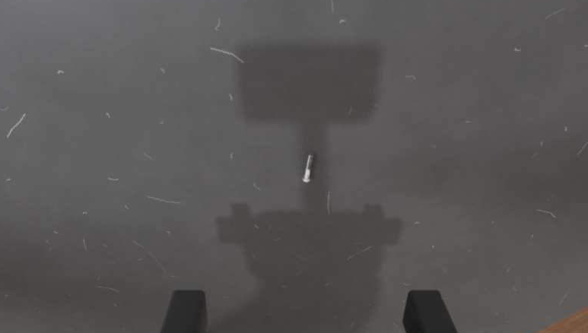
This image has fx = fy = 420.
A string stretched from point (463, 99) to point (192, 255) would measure 21.3 centimetres.
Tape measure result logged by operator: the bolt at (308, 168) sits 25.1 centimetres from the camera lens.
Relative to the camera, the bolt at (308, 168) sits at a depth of 25.1 centimetres.
